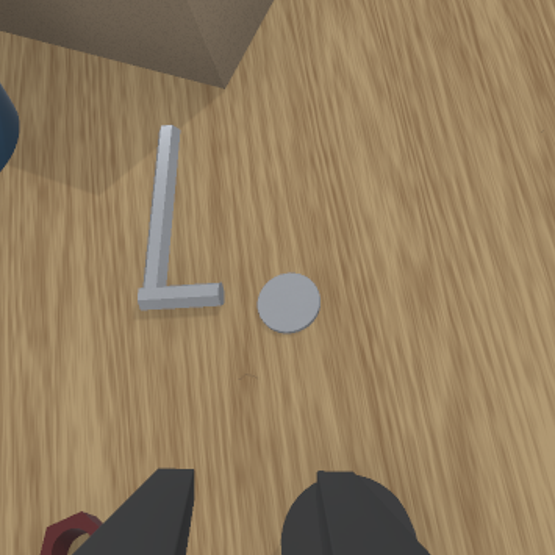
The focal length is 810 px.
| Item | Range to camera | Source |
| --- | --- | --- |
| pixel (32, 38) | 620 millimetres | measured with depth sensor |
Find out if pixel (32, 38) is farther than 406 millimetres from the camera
yes
